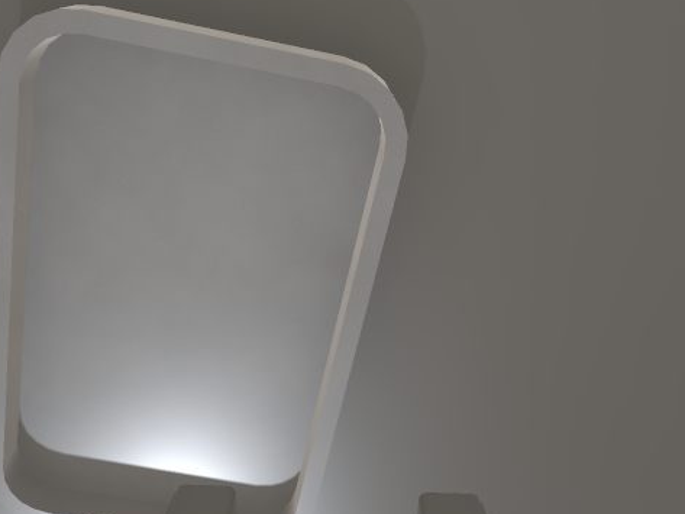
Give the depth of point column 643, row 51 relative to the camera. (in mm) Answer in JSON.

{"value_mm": 255}

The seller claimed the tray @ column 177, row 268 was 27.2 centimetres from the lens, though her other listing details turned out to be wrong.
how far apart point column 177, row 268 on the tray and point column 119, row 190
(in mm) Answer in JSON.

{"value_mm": 36}

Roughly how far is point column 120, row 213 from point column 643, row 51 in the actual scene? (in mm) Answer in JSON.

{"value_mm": 190}

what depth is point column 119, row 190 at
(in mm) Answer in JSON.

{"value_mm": 262}

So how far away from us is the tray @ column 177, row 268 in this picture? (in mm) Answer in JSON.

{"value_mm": 274}

